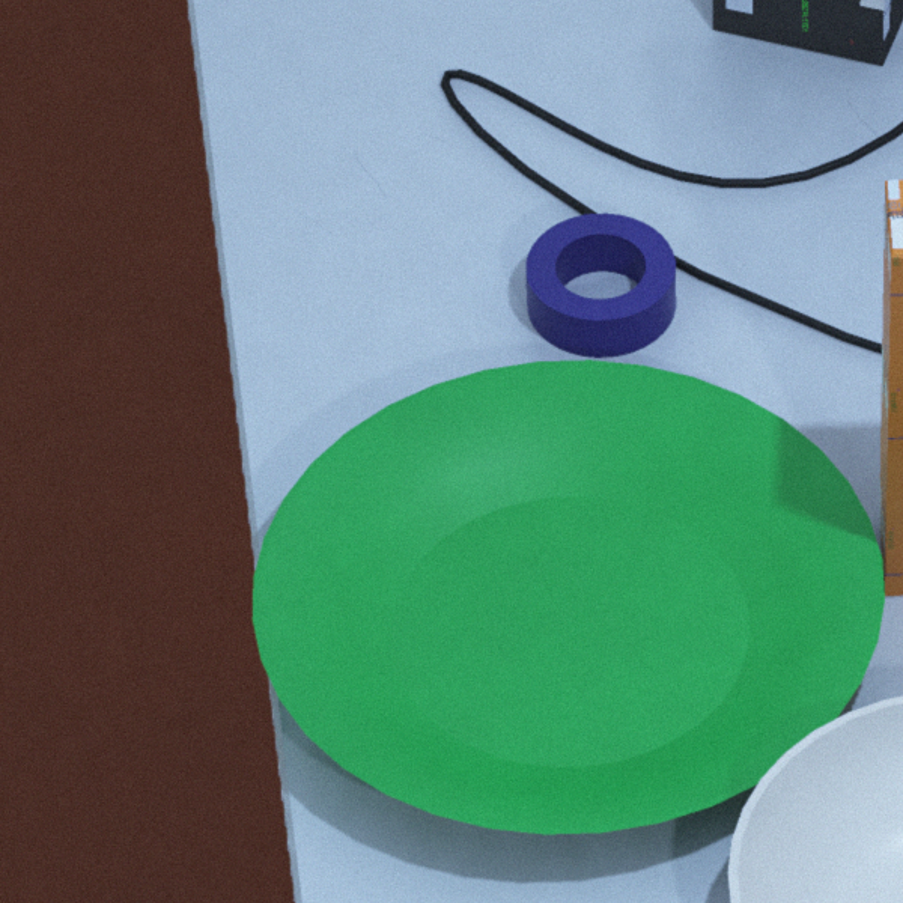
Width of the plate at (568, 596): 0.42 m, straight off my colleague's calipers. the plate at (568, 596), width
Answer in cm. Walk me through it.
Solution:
Real size = 42.0 cm, as given
Answer: 42.0 cm
